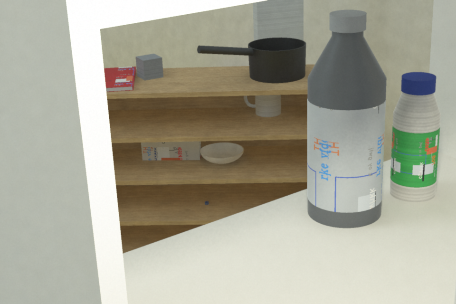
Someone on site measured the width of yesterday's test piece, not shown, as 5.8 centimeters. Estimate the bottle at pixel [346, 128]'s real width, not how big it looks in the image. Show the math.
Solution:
Depth ≈ 63.3 cm
Endpoints: (307, 118), (384, 118)
Size in pixels = 384 - 307 = 77 px
Focal length ≈ 750 px
Actual size = depth · size in pixels / focal length = 63.3 · 77 / 750 = 6.5 cm
